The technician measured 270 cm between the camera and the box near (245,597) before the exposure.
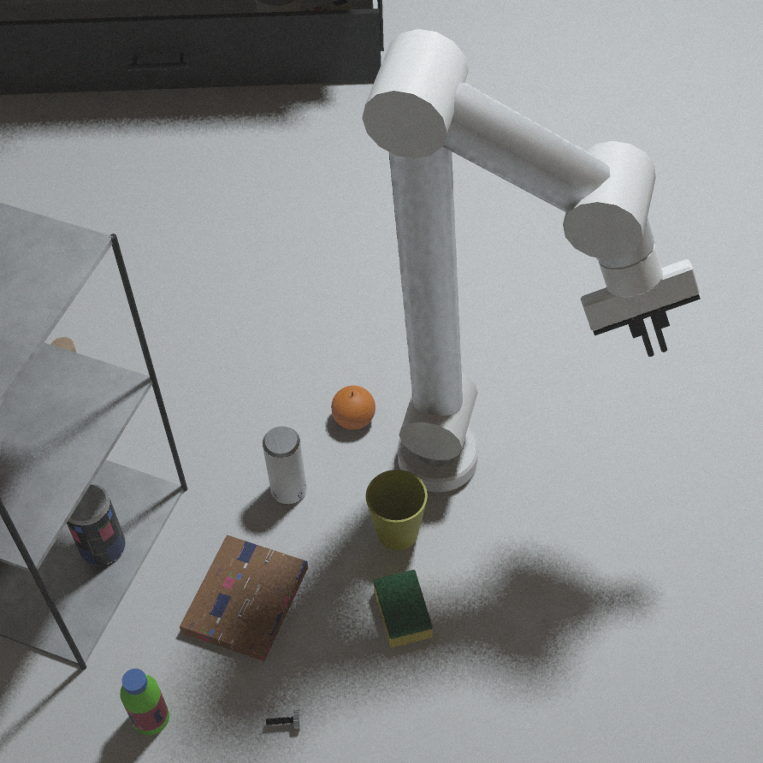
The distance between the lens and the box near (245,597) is 270 cm.
